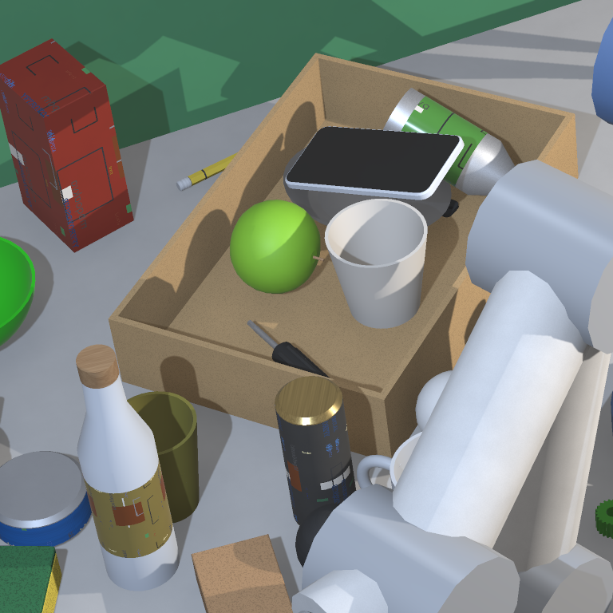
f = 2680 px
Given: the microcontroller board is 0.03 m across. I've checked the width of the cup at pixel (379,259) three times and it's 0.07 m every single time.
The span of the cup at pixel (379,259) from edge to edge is 0.07 m.
